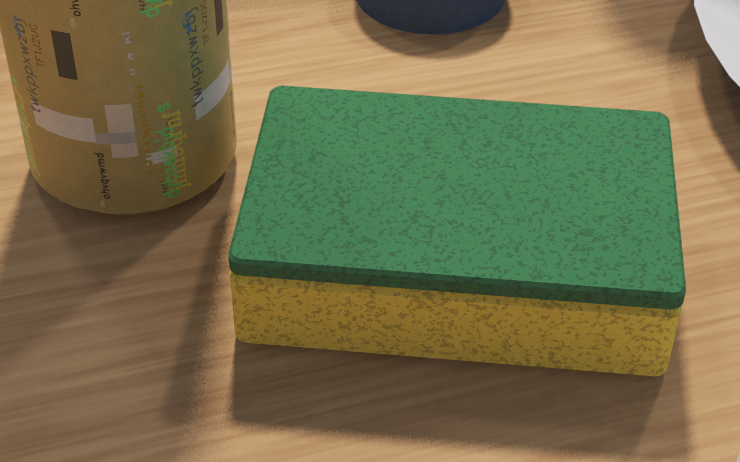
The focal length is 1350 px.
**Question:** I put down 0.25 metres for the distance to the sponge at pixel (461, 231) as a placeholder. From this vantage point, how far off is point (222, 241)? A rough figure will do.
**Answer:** 0.39 metres

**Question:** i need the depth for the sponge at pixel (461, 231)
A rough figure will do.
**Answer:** 0.35 metres

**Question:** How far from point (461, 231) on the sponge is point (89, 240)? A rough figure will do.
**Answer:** 0.11 metres

